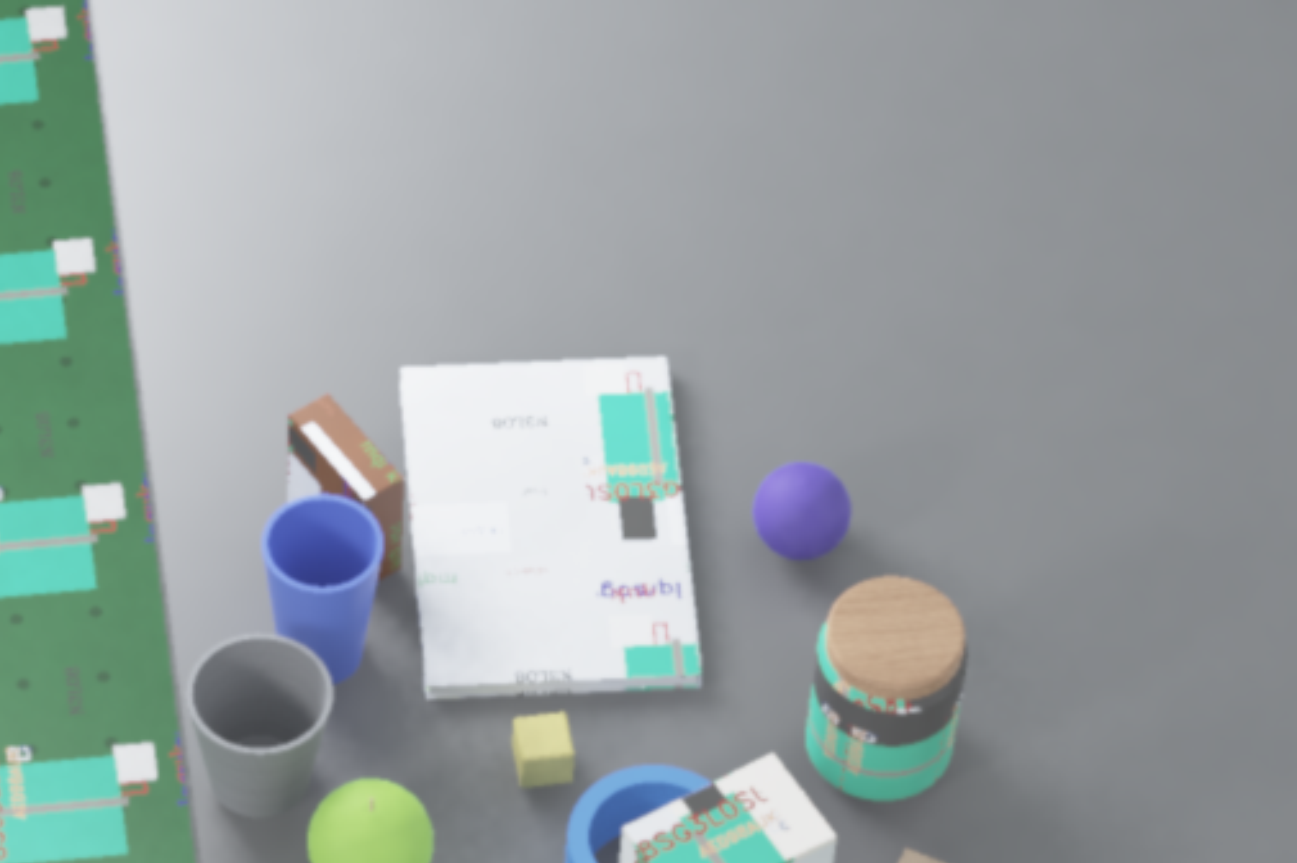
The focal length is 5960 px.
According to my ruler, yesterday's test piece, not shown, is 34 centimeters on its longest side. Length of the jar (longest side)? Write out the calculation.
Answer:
Depth ~ 333.3 cm
Endpoints: (868, 798), (905, 578)
Apparent size = sqrt((905 - 868)**2 + (798 - 578)**2) = 223 px
Real size = depth * apparent size / focal length = 333.3 * 223 / 5960 = 12.5 cm
